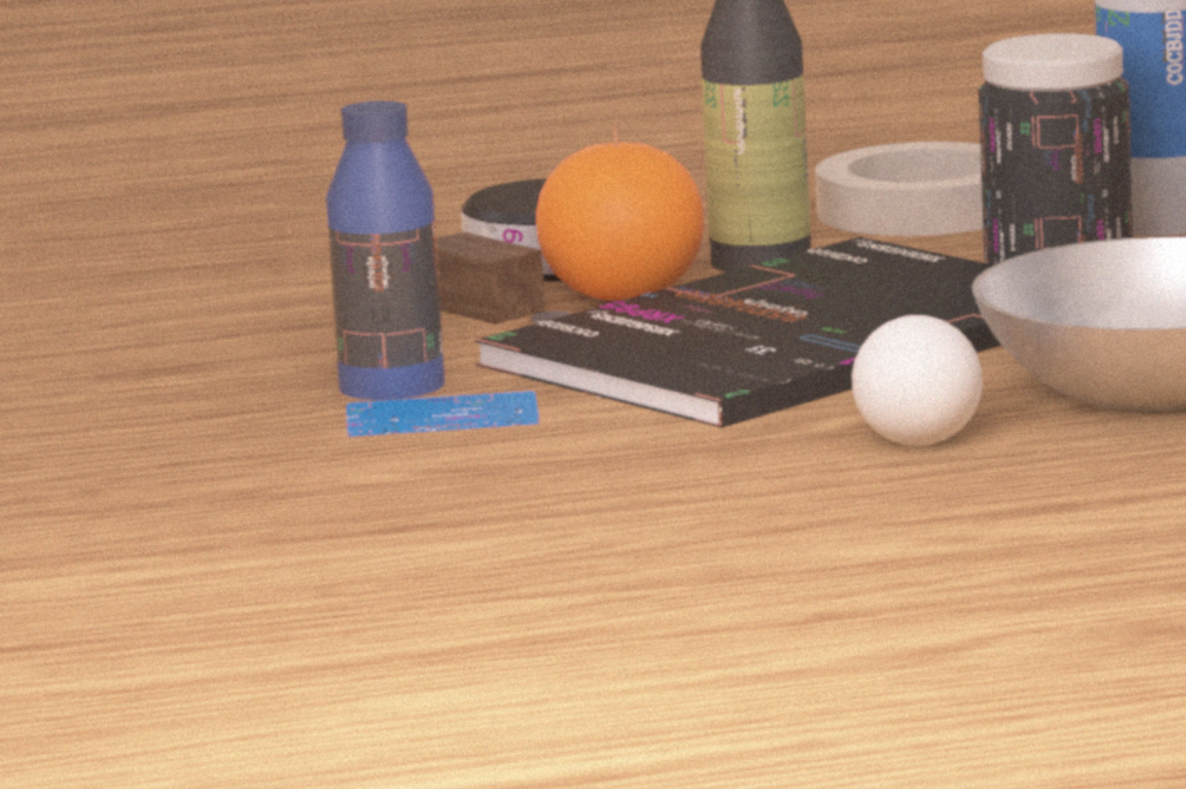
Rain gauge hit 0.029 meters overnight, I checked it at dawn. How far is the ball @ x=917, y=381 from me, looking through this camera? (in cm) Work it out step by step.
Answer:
Physical size: about 5.6 cm
Endpoints: (852, 380), (981, 380)
Apparent size = 981 - 852 = 129 px
Focal length: about 5150 px
Distance from the camera = focal length * physical size / apparent size = 5150 * 5.6 / 129 = 223.6 cm
